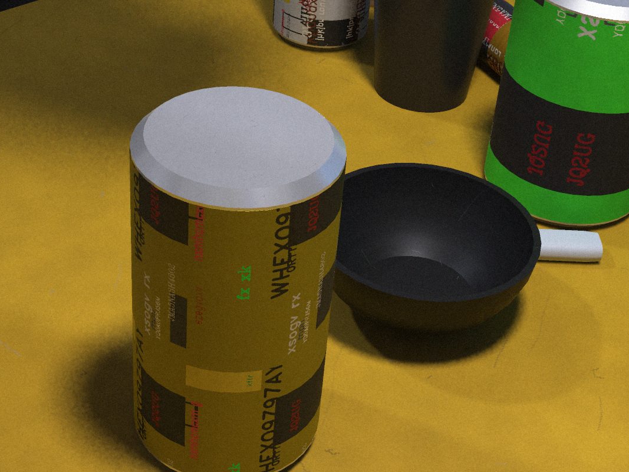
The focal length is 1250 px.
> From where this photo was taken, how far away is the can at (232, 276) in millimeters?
About 370 millimetres
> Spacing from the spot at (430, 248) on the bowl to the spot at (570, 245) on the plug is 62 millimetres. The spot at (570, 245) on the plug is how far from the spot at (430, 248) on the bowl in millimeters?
62 millimetres
